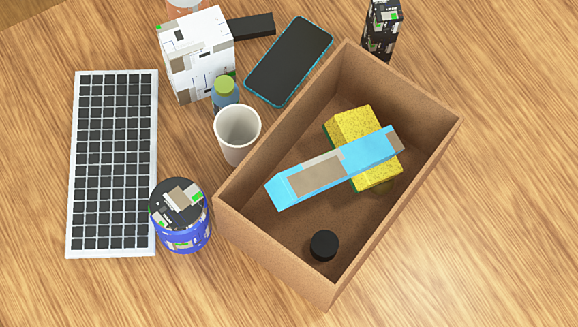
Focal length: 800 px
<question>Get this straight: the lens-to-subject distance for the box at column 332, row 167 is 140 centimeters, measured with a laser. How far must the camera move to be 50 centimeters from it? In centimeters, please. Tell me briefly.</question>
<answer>That would be 90 centimeters.</answer>
